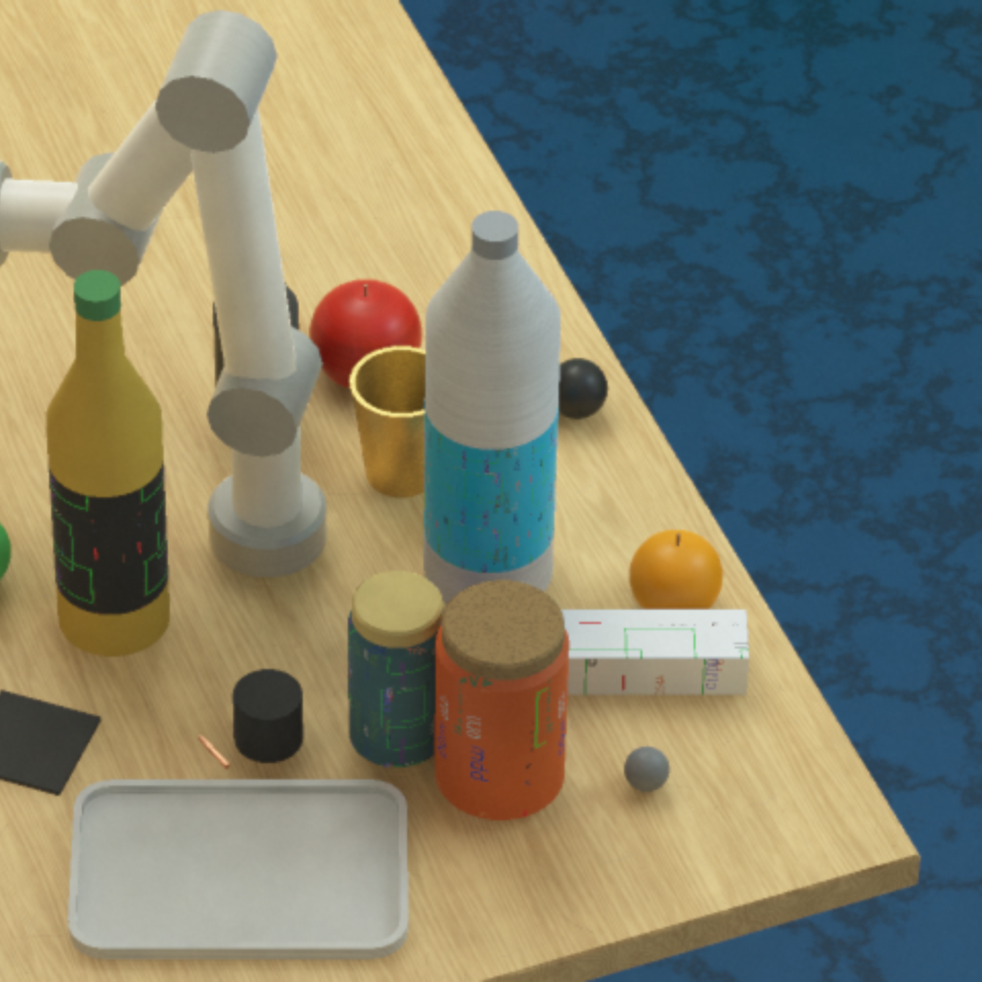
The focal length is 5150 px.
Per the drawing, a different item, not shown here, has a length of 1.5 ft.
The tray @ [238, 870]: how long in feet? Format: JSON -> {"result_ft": 0.7}
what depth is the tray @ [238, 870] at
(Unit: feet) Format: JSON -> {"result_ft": 10.9}
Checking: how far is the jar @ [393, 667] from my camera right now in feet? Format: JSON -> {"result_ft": 10.8}
